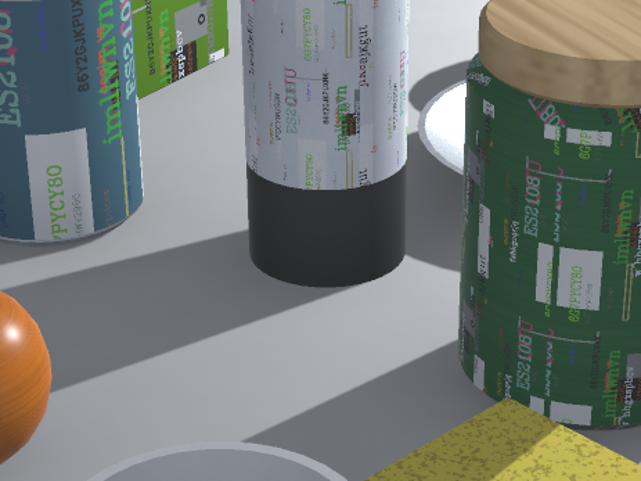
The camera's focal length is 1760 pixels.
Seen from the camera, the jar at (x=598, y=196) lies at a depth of 518 millimeters.
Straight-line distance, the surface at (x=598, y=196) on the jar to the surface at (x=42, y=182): 236 millimeters.
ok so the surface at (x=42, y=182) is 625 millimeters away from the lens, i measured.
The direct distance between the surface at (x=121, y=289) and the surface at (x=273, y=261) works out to 54 millimeters.
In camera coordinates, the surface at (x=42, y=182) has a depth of 625 millimeters.
